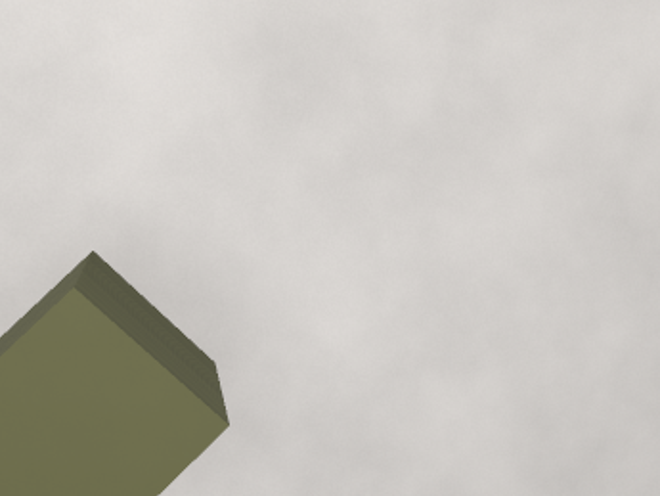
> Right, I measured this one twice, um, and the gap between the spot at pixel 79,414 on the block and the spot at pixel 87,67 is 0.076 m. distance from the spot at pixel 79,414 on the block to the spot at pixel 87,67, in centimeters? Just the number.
7.6
